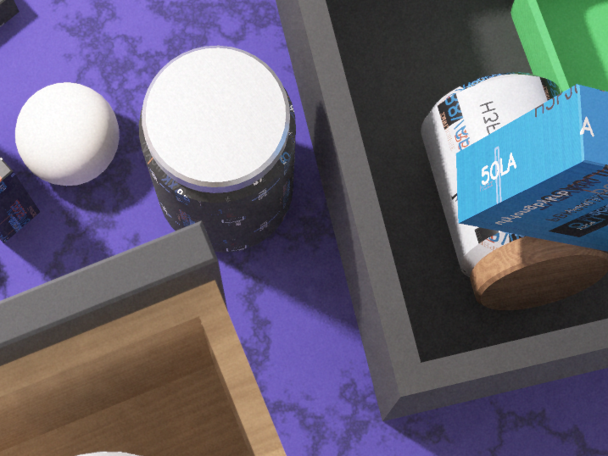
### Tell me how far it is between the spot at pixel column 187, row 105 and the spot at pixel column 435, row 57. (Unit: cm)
20.5

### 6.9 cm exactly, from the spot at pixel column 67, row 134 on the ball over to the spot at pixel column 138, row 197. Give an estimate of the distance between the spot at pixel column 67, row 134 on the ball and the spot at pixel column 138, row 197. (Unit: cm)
6.9

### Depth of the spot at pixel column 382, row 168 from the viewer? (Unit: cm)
84.6

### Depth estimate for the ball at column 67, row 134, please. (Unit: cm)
79.1

